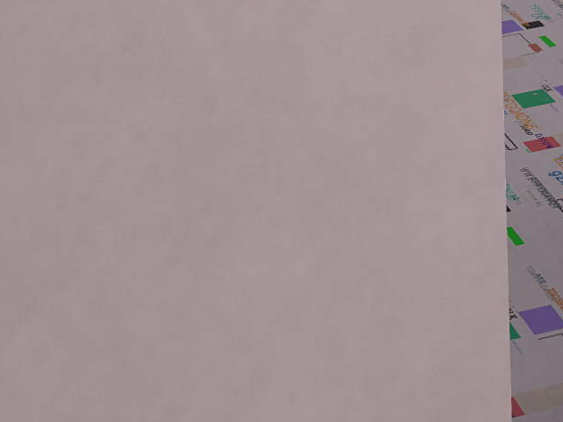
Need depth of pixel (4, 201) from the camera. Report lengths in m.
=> 0.413 metres
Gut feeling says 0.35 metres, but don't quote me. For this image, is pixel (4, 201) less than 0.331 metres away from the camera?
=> no
